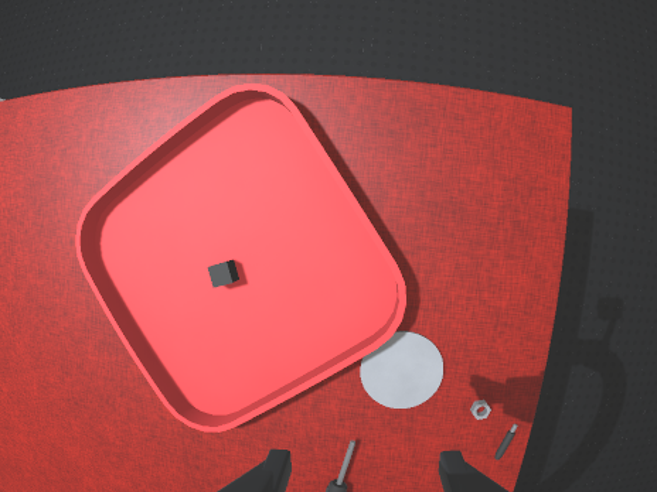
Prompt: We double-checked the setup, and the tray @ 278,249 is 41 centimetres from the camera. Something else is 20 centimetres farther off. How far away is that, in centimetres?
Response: 61 centimetres

